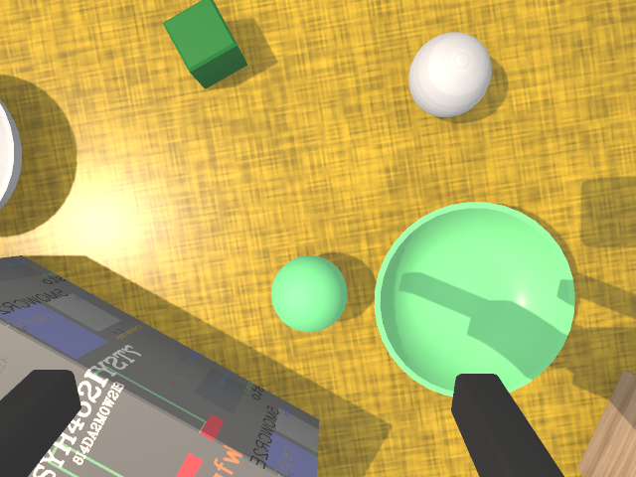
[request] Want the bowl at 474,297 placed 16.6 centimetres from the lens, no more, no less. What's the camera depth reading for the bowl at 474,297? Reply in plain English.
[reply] That's 22 centimetres.
